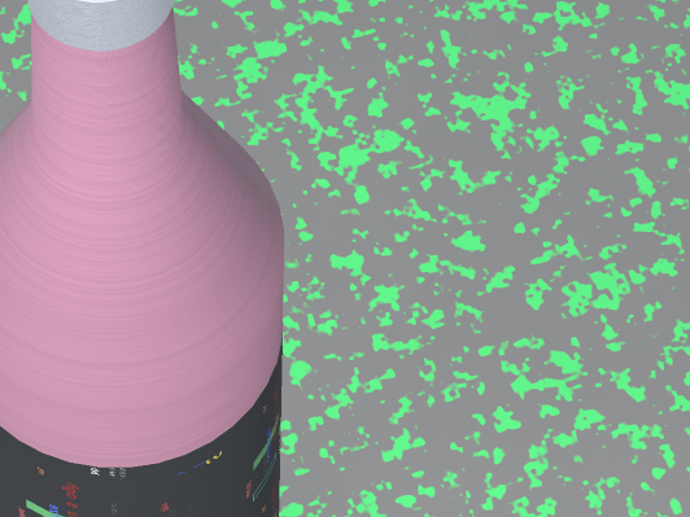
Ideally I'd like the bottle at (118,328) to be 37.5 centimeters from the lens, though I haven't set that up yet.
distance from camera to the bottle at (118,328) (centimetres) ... 81.8
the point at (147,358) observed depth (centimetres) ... 82.4
